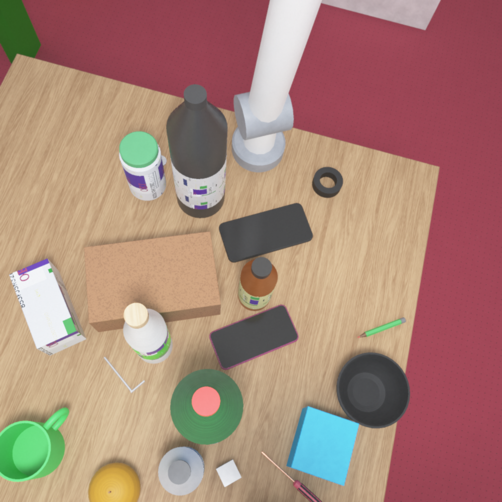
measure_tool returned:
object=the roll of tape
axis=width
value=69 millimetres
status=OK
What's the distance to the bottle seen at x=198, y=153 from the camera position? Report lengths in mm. 987
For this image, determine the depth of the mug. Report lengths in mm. 1076
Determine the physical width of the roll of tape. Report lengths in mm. 69
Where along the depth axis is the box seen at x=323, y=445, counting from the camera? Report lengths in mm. 1045
